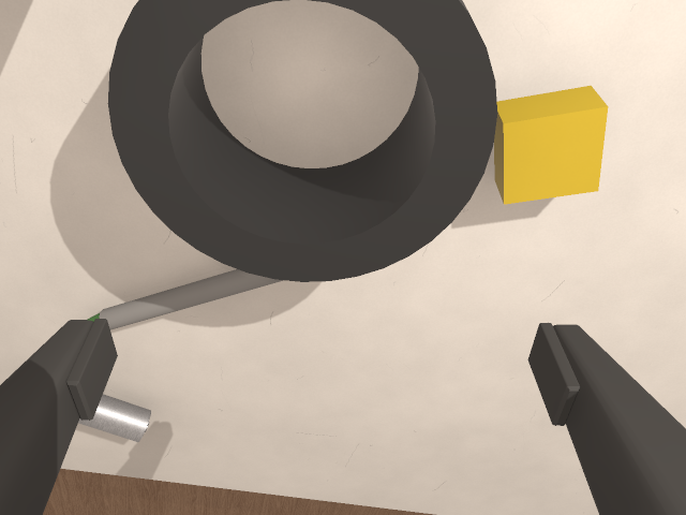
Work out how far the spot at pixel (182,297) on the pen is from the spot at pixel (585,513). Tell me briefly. 31cm or so.
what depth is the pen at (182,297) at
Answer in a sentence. That's 25.8cm.
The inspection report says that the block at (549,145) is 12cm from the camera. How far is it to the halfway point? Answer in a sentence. That comes to 6cm.
